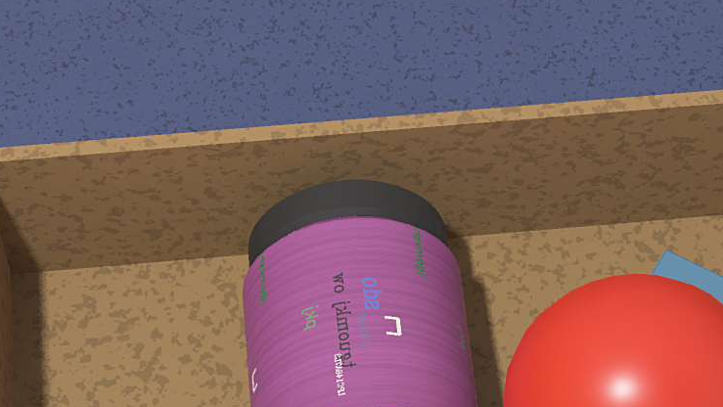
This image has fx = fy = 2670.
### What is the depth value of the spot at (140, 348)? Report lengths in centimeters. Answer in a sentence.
That's 90.3 centimeters.

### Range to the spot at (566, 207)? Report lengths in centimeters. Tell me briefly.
Depth: 91.3 centimeters.

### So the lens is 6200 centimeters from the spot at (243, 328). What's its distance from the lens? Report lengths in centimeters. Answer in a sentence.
It looks closer to 90.7 centimeters, so I'd double-check that 6200 centimeters.

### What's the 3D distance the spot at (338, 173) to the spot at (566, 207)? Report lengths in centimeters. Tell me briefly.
~8.5 centimeters

